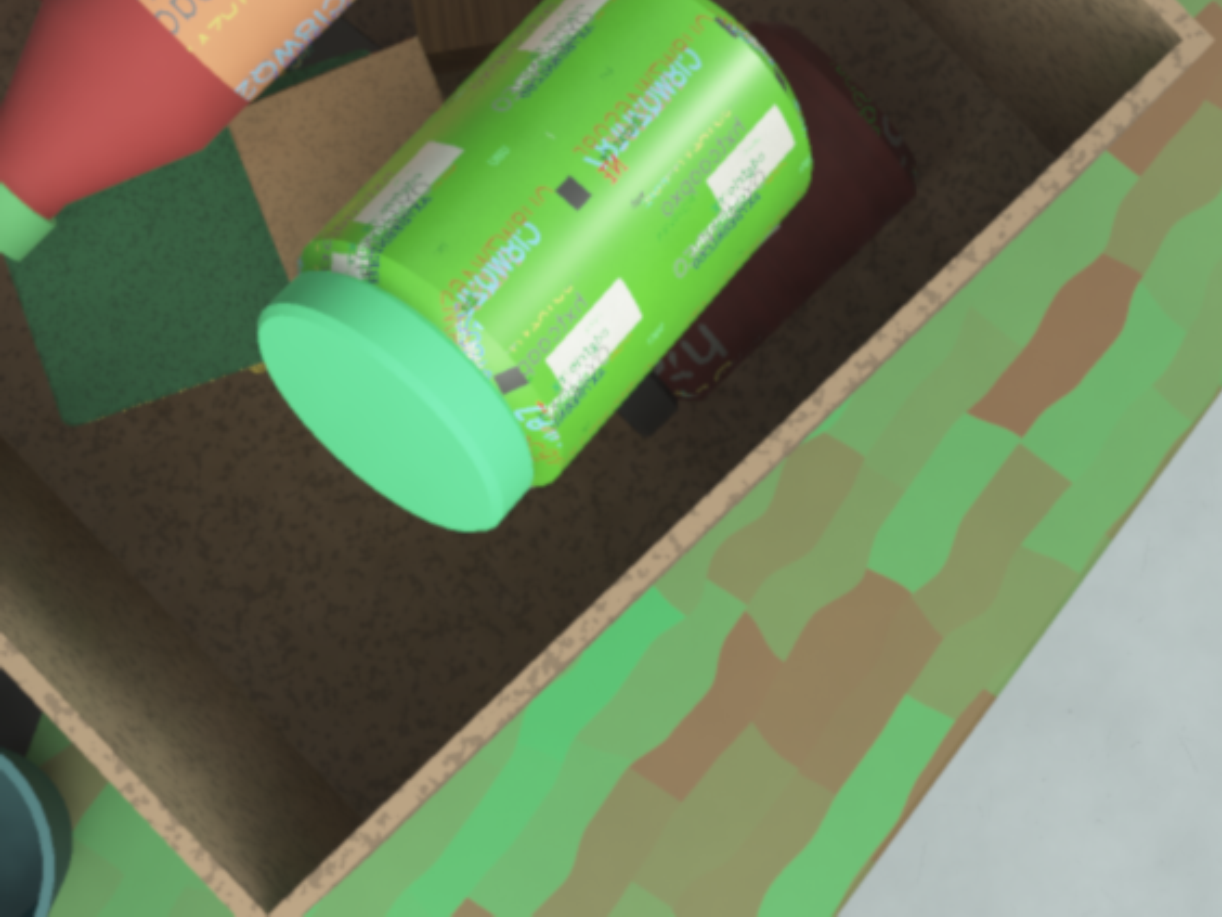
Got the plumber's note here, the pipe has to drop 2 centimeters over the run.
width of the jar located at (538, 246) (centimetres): 7.7
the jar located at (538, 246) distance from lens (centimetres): 66
